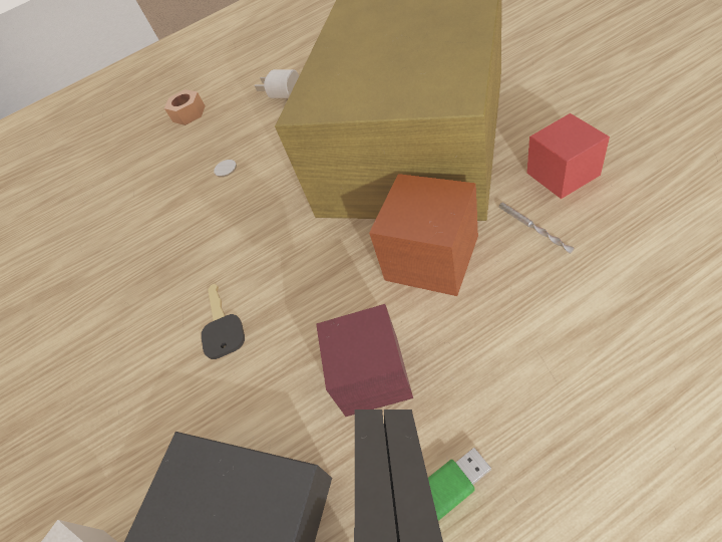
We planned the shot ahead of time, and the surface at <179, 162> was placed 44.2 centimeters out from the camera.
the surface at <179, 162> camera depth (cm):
44.2
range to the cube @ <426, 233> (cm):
26.2
